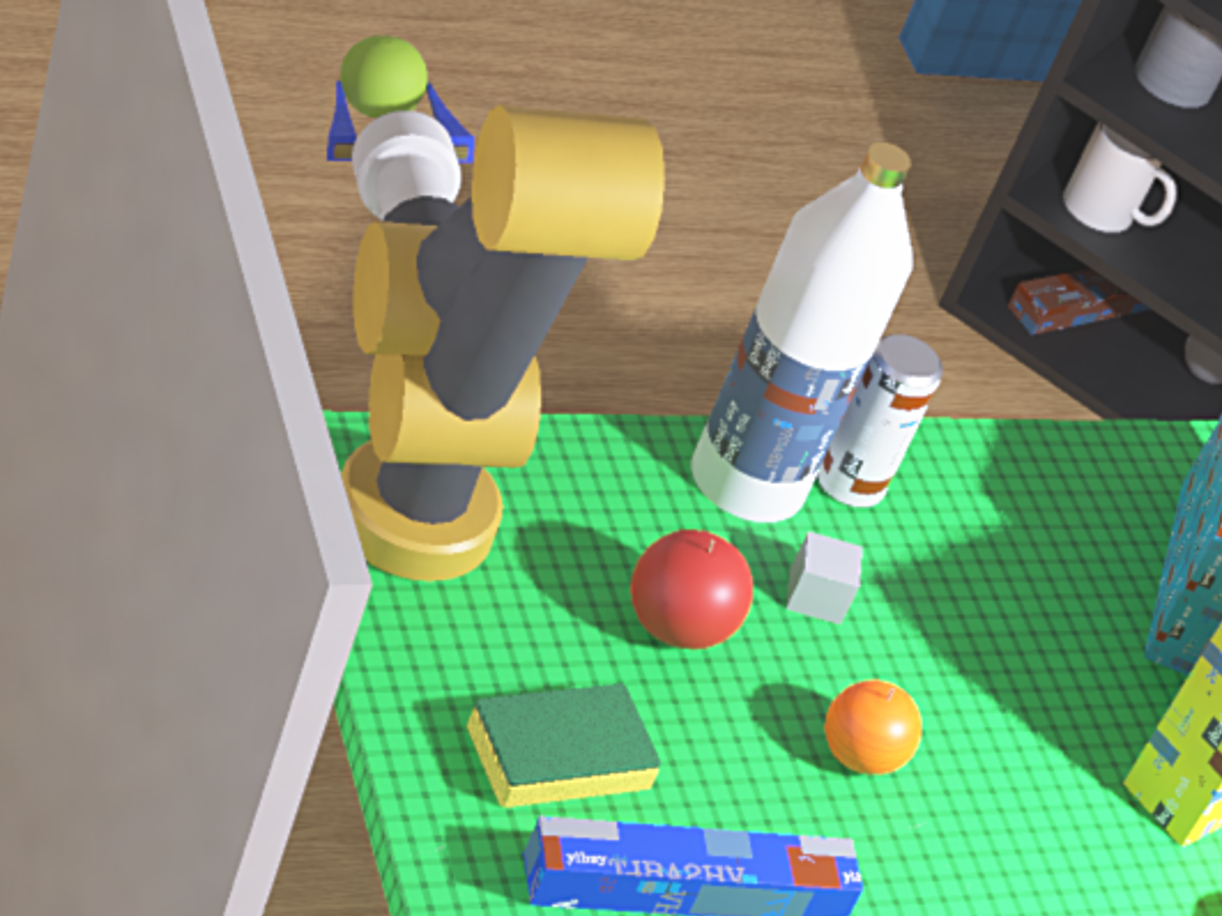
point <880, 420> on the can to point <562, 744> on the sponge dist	0.4m
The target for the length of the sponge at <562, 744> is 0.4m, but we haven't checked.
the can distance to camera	2.3m
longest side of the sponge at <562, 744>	0.1m
